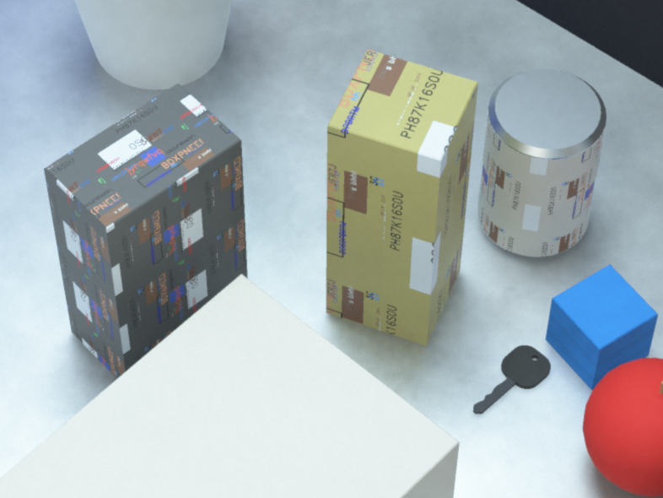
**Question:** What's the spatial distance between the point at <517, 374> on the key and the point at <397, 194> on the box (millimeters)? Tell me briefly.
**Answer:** About 165mm.

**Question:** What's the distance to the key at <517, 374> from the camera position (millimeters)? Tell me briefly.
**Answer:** 1262mm from the camera.

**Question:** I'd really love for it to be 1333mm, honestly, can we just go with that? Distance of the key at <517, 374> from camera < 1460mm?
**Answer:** Yes

